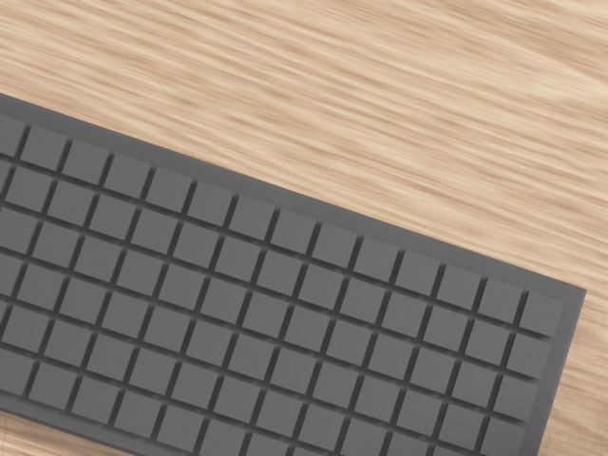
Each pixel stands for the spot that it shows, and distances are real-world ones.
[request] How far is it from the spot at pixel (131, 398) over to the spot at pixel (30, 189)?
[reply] Around 0.1 m.
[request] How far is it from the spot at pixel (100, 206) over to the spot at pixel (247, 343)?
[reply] Around 0.087 m.
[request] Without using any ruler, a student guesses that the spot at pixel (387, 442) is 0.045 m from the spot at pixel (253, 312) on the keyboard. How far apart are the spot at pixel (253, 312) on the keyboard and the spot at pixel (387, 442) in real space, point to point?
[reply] Around 0.08 m.
